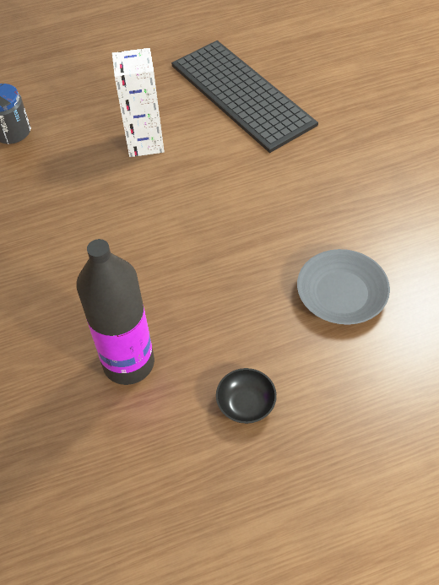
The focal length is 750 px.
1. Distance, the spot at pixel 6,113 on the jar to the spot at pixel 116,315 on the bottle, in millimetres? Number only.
651
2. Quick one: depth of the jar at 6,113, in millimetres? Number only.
1499
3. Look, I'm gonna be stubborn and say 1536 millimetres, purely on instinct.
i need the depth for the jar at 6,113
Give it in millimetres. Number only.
1499
